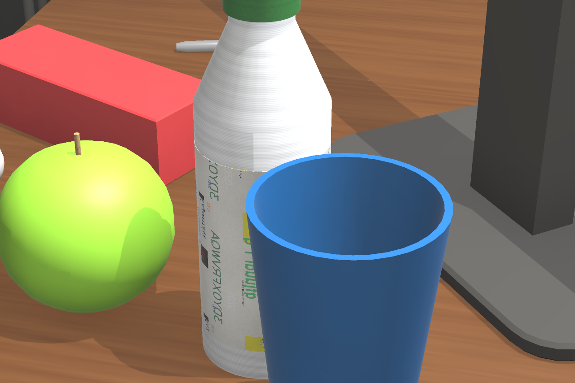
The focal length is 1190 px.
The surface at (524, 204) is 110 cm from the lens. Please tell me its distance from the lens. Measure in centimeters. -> It's 110 cm, as stated.
